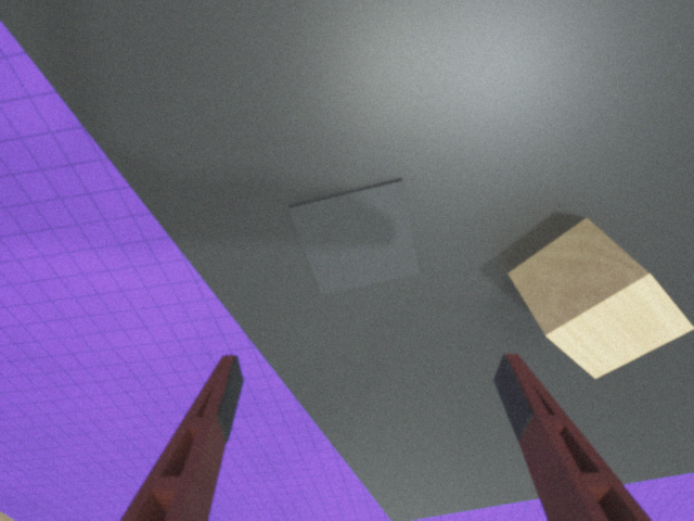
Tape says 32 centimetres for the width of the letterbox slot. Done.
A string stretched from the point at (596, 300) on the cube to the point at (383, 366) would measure 13.4 centimetres.
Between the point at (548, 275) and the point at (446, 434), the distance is 17.7 centimetres.
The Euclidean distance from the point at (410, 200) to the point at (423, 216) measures 1.2 centimetres.
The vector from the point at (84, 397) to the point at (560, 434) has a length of 30.2 centimetres.
